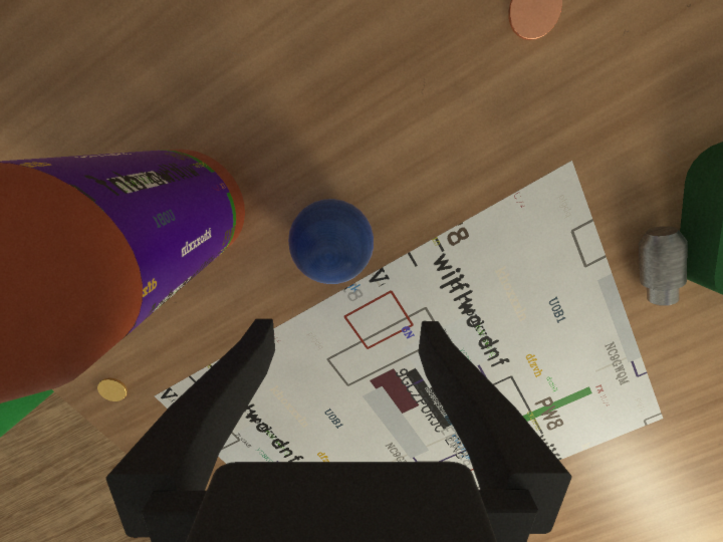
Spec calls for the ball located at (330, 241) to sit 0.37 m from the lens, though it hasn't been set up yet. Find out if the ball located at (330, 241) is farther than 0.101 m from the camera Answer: Yes.
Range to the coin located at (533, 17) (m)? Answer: ~0.154 m.
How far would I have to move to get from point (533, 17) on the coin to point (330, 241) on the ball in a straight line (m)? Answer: ~0.138 m.
